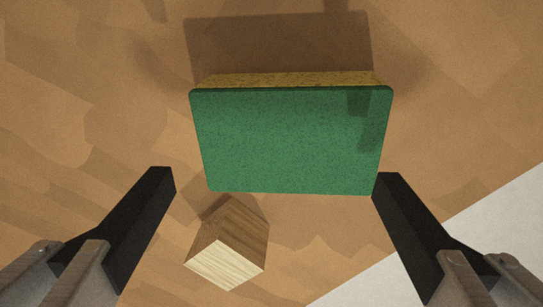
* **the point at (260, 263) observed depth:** 206 millimeters
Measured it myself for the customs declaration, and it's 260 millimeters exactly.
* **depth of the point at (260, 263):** 260 millimeters
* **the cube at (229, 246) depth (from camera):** 244 millimeters
